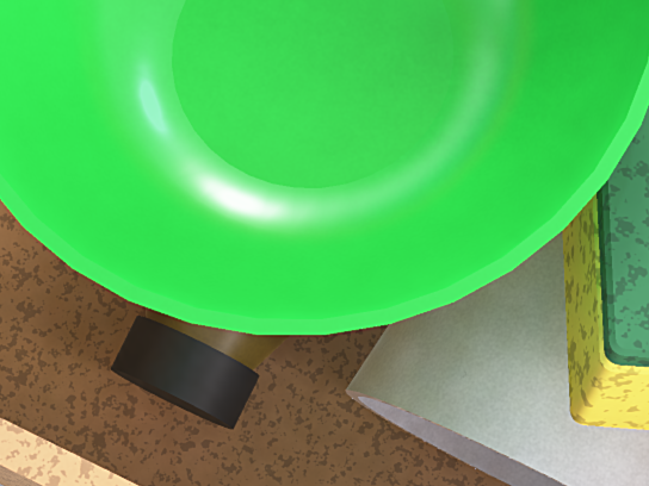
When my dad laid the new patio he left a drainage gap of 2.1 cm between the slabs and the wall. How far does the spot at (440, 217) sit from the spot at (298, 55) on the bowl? roughly 4.6 cm
